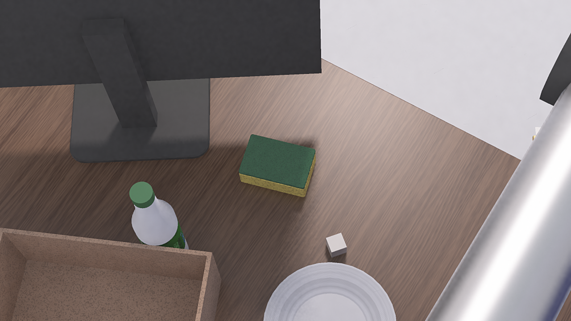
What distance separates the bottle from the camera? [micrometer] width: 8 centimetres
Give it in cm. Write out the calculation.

Actual span = 8.0 cm (your figure)
Endpoints: (133, 228), (174, 211)
Span in pixels = √((174 − 133)² + (228 − 211)²) = 44 px
Focal length ≈ 960 px
Distance from the camera = focal length × actual span / span in pixels = 960 × 8.0 / 44 = 174.5 cm
